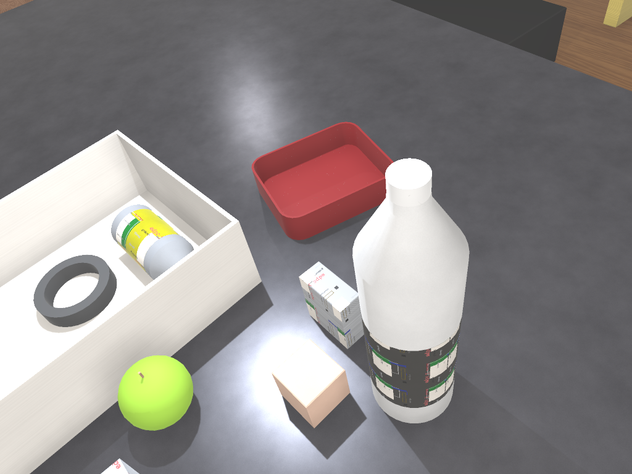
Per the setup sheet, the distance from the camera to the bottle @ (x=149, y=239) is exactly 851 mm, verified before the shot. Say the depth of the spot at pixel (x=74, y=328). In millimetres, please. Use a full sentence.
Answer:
Relative to the camera, the spot at pixel (x=74, y=328) sits at a depth of 860 mm.
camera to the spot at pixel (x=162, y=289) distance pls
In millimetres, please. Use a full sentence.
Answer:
The camera depth at the spot at pixel (x=162, y=289) is 717 mm.
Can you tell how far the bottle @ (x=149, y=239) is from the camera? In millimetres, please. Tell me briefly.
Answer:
The depth of the bottle @ (x=149, y=239) is 851 mm.
